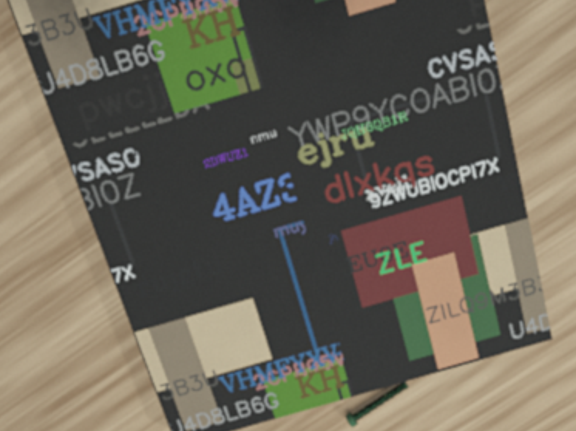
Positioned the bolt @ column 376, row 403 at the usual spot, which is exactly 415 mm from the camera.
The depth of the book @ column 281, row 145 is 360 mm.
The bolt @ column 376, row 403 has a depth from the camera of 415 mm.
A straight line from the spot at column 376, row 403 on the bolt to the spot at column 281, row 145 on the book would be 174 mm long.
